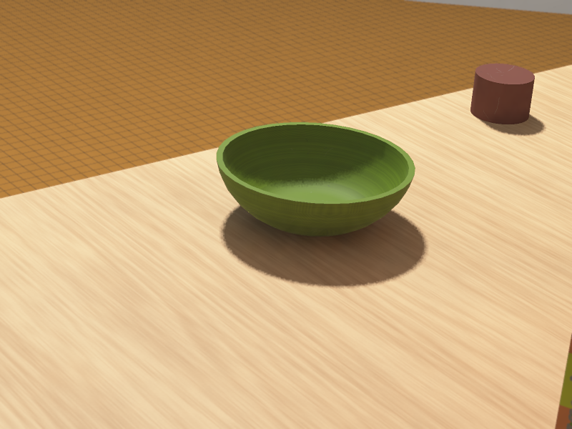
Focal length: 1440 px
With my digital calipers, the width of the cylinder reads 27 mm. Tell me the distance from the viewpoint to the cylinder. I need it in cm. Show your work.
Physical span ≈ 2.7 cm (given)
Edges: (472, 89), (531, 98)
Span in the image = √((531 − 472)² + (98 − 89)²) = 60 px
Depth = focal length × physical span / span in the image = 1440 × 2.7 / 60 = 64.8 cm
